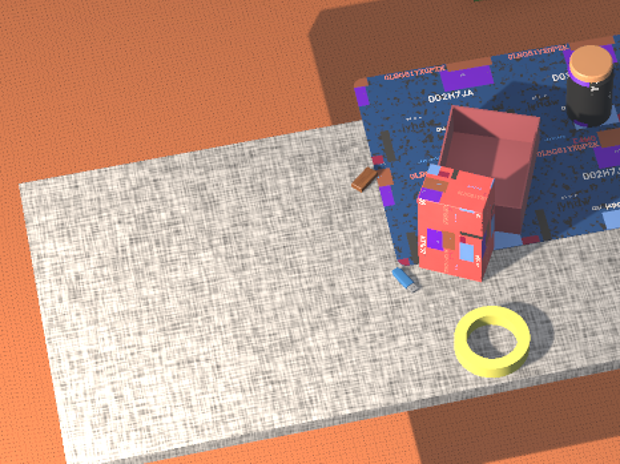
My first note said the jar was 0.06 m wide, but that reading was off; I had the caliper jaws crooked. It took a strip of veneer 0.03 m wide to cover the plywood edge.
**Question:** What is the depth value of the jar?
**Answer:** ~4.2 m

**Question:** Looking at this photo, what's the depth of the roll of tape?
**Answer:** ~3.99 m

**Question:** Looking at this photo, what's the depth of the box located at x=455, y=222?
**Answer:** ~4.01 m

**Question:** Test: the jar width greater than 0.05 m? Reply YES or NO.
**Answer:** YES

